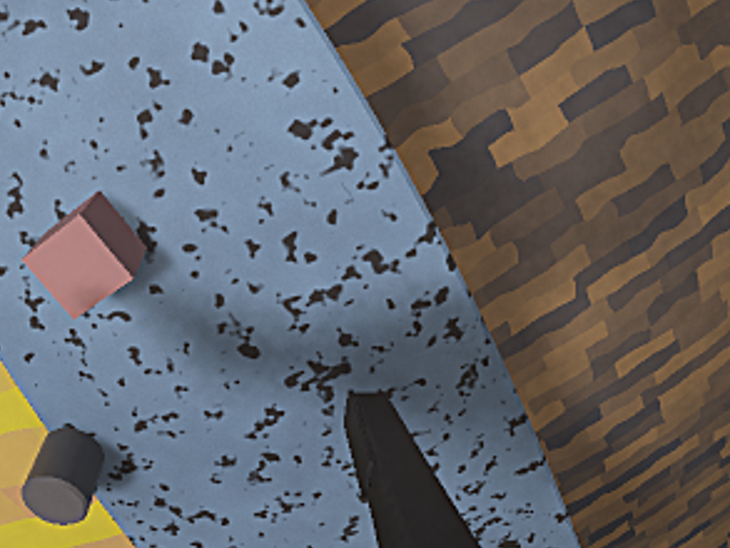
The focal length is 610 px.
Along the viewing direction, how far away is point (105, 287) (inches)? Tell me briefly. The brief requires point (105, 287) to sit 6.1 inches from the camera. 7.1 inches or so.
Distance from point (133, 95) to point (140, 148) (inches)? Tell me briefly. Estimated: 0.7 inches.
